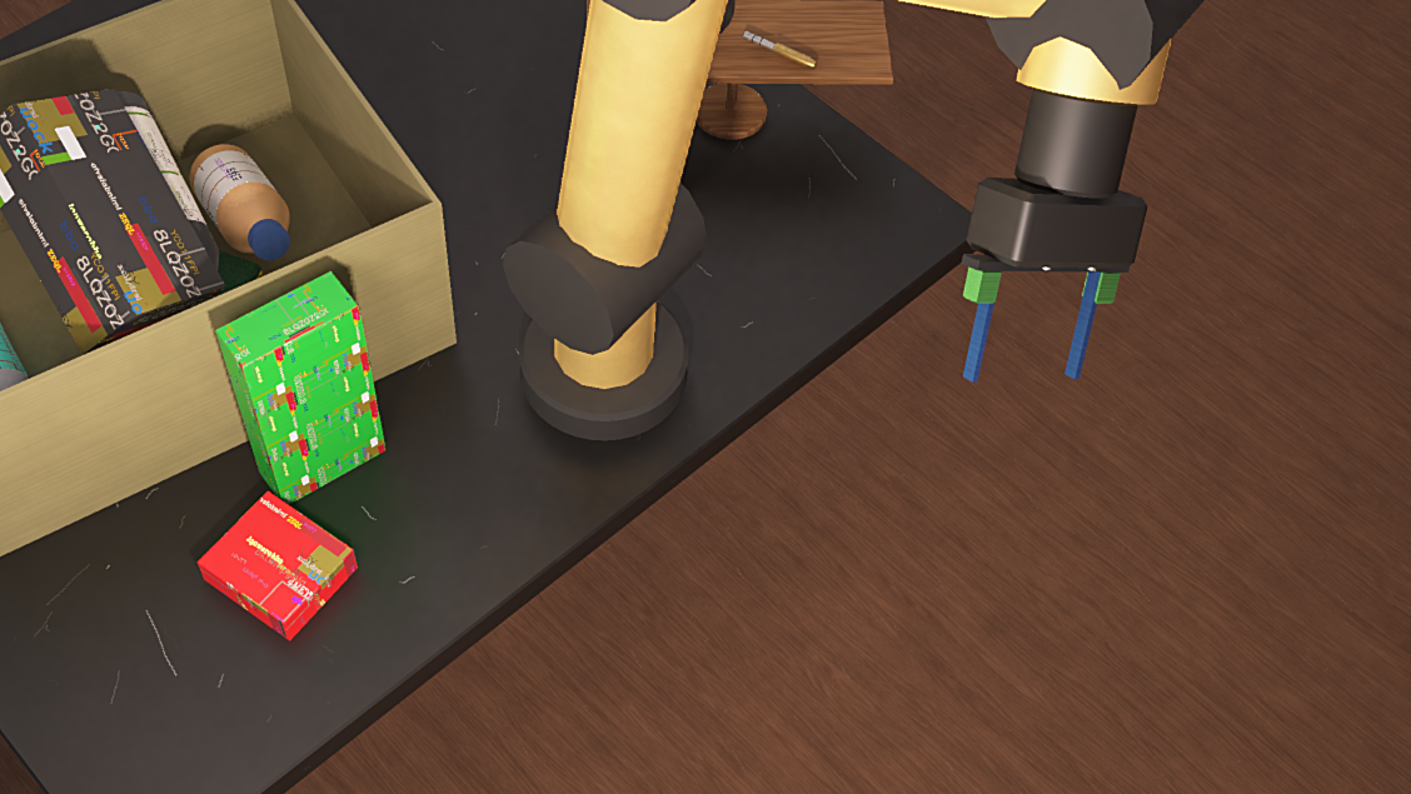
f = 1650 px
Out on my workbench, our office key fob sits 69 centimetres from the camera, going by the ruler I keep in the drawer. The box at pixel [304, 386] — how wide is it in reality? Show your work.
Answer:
Depth ≈ 117.2 cm
Edge pixels: (241, 409), (370, 369)
Apparent size = √((370 − 241)² + (409 − 369)²) = 135 px
Real size = depth × apparent size ÷ focal length = 117.2 × 135 ÷ 1650 = 9.6 cm
